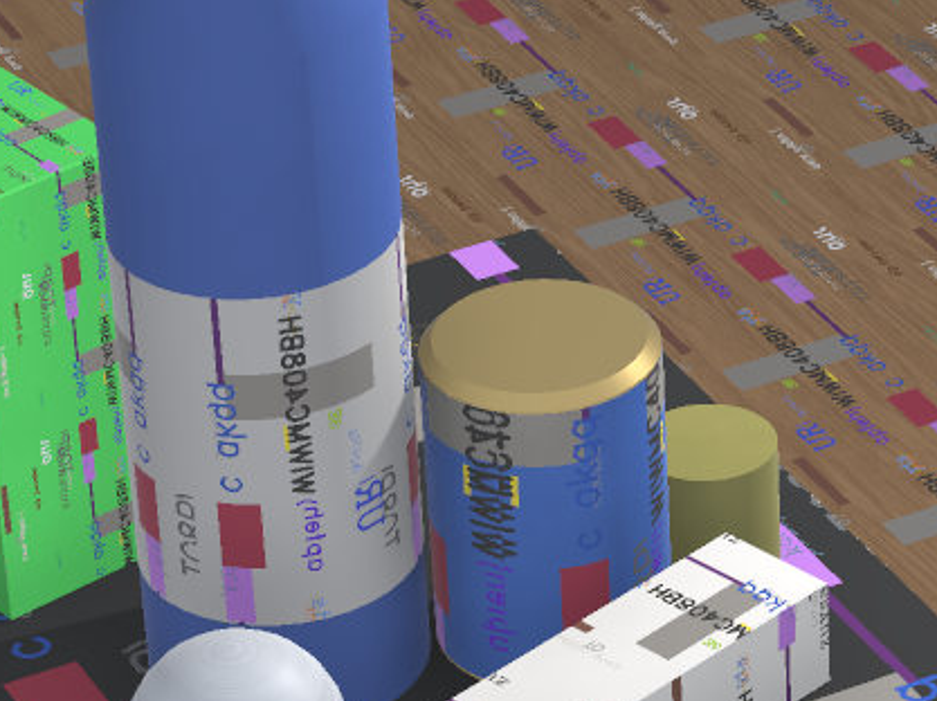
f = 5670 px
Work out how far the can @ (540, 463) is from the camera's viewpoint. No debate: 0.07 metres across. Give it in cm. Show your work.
Physical span: about 7.0 cm (your figure)
Opposite edges: (428, 484), (666, 469)
Apparent span = sqrt((666 - 428)^2 + (484 - 469)^2) = 238 px
Depth = focal length * physical span / apparent span = 5670 * 7.0 / 238 = 166.8 cm
